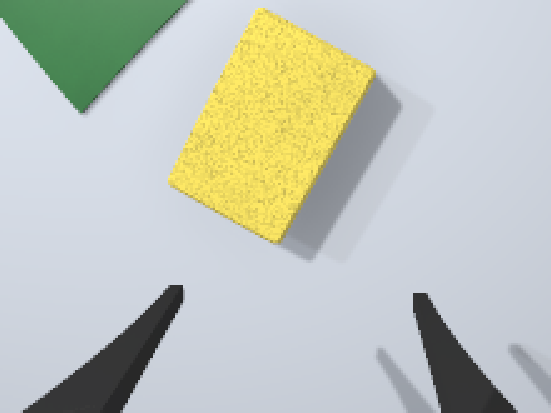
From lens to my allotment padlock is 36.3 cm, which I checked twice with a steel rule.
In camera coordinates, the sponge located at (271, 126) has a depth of 26.7 cm.
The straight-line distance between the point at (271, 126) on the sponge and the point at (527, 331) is 20.2 cm.
